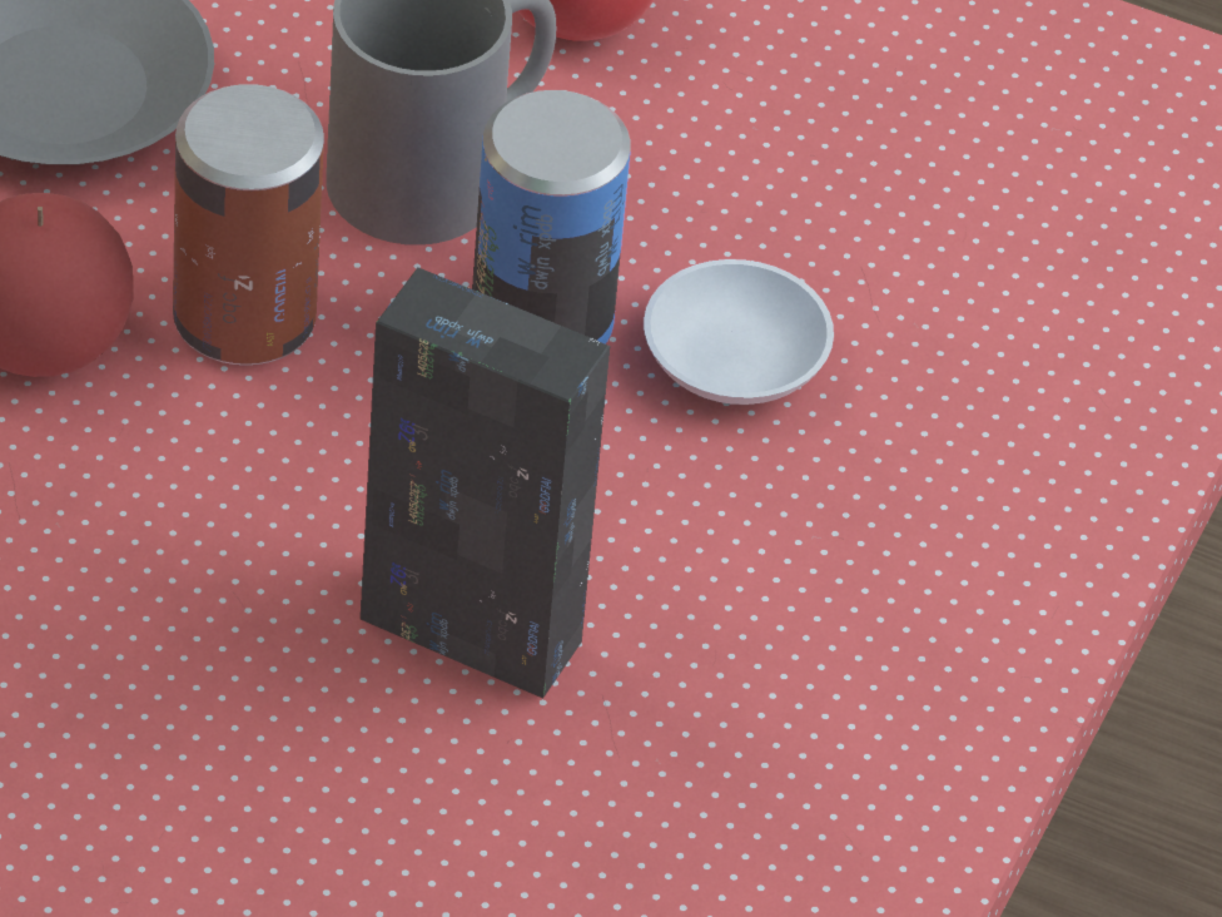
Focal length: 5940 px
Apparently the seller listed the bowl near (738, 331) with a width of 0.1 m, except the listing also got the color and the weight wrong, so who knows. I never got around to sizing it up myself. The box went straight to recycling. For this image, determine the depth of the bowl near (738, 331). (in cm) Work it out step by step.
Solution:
Real span ≈ 8.6 cm
Endpoints: (645, 331), (833, 331)
Span in the image = 833 - 645 = 188 px
Depth = focal length × real span / span in the image = 5940 × 8.6 / 188 = 271.7 cm
